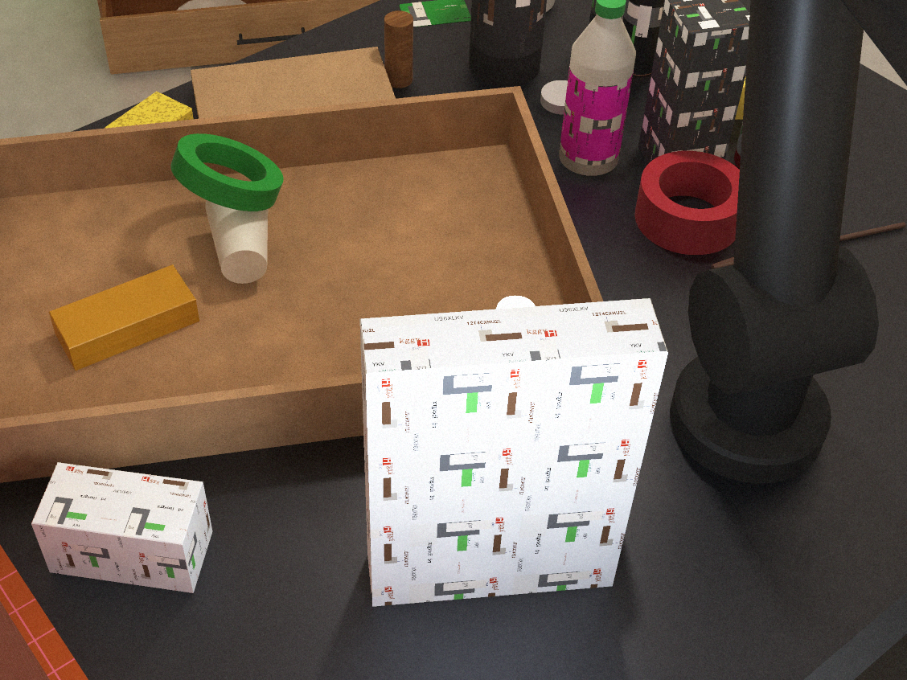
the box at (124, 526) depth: 39.3in.
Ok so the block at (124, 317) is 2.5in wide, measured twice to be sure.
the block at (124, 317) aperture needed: 2.5in.
